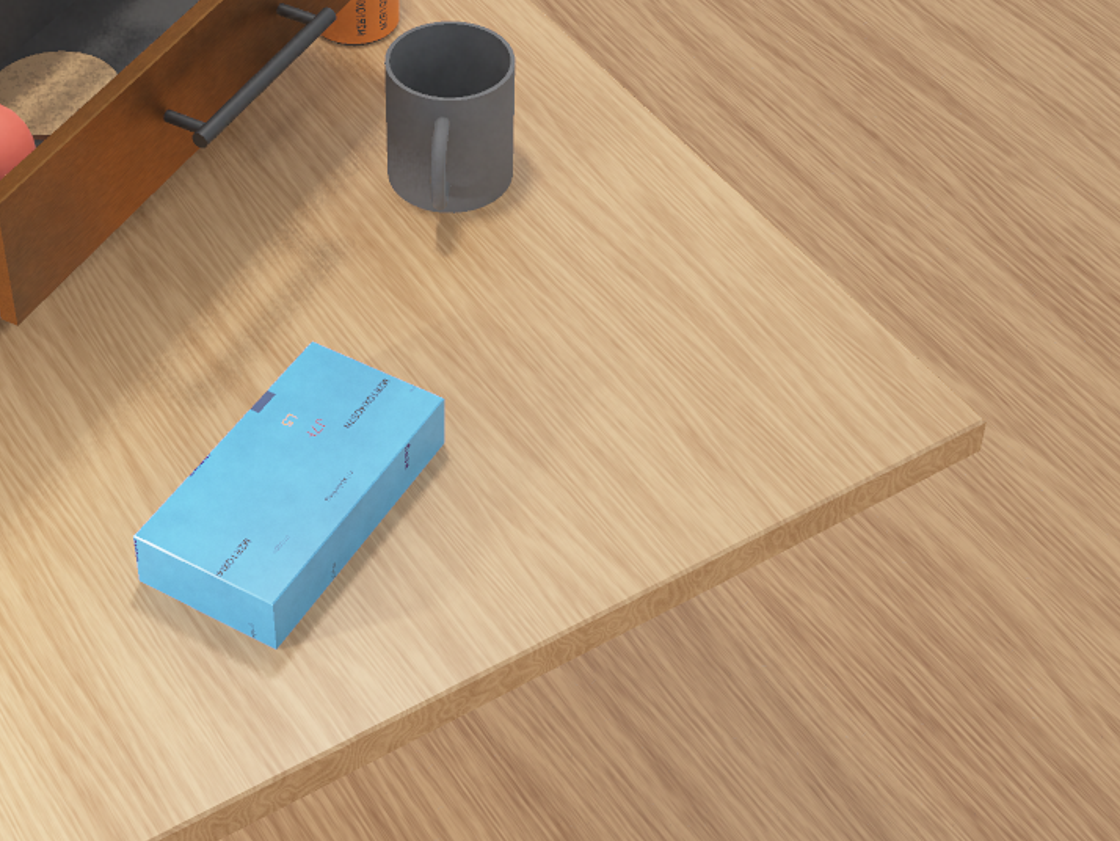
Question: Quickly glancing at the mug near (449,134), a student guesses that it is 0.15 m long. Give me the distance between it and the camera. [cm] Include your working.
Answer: Physical size ≈ 13.1 cm
Endpoints: (449, 21), (449, 212)
Apparent size = 212 - 21 = 191 px
Focal length ≈ 2260 px
Depth = focal length × physical size / apparent size = 2260 × 13.1 / 191 = 155.0 cm
